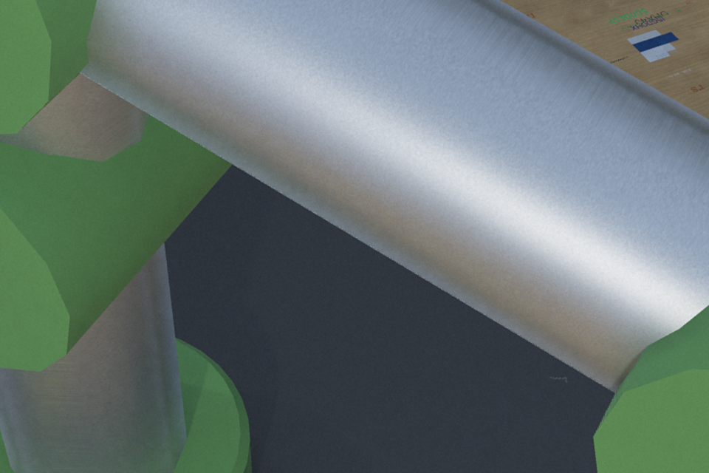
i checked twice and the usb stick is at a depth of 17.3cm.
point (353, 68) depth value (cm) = 34.9
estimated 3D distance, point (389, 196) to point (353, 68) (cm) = 3.4
